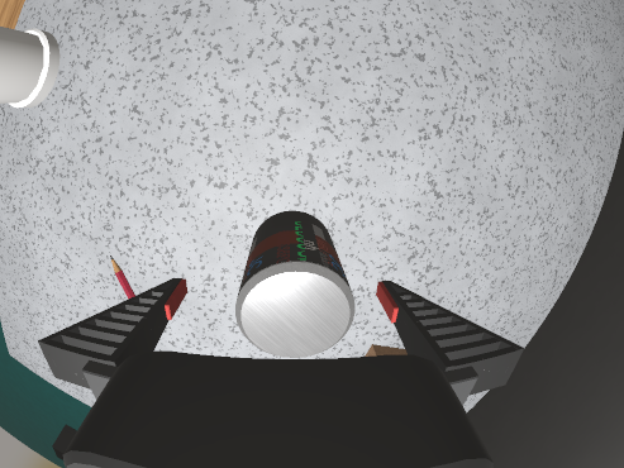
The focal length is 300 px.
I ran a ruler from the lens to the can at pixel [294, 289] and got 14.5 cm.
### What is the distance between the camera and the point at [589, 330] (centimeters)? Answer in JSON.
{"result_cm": 28.5}

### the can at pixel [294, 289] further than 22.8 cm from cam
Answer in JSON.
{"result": false}

